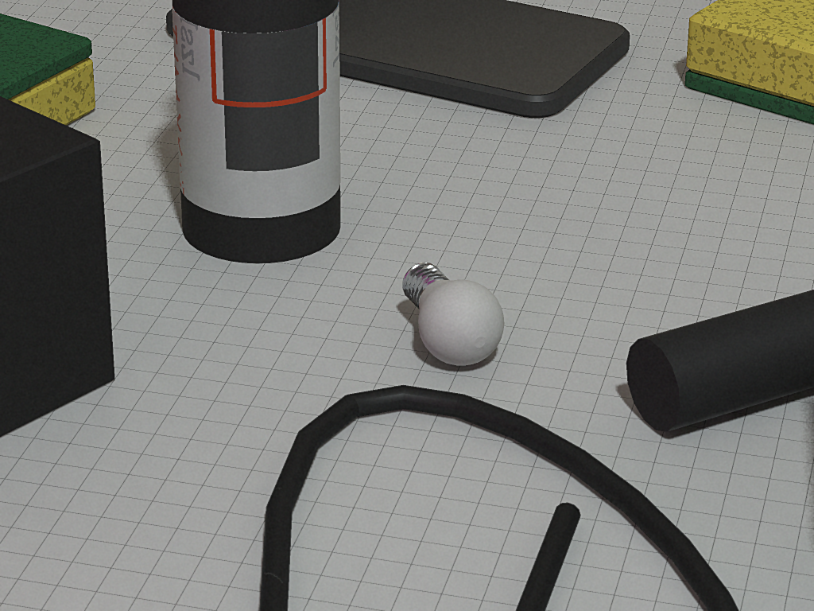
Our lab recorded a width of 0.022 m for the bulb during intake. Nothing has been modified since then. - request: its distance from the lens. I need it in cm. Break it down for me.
True size = 2.2 cm (your figure)
Opposite edges: (432, 354), (463, 280)
Size in pixels = sqrt((463 - 432)^2 + (354 - 280)^2) = 80 px
Focal length ≈ 2410 px
Depth = focal length * true size / size in pixels = 2410 * 2.2 / 80 = 66.3 cm
